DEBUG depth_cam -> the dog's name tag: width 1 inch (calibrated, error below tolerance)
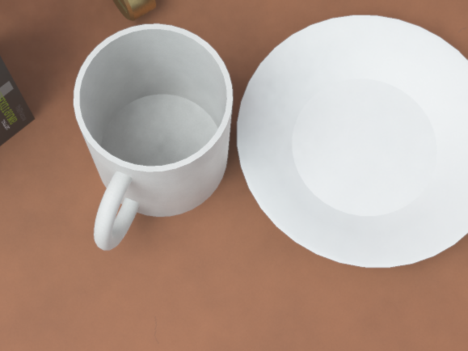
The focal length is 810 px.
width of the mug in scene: 3 inches
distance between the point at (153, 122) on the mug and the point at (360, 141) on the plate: 5.2 inches
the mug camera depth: 20.3 inches
